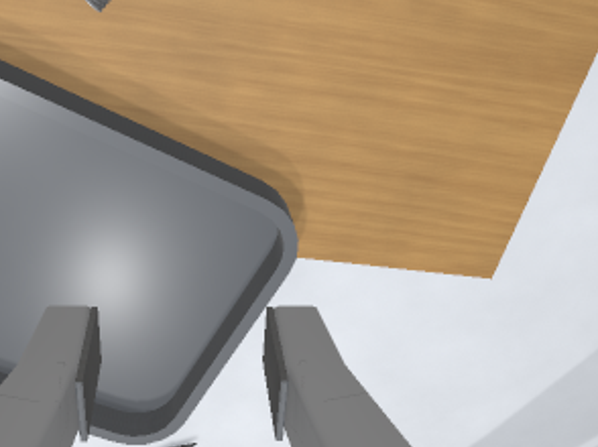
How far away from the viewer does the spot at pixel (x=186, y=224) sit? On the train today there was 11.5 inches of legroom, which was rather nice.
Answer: 13.7 inches.
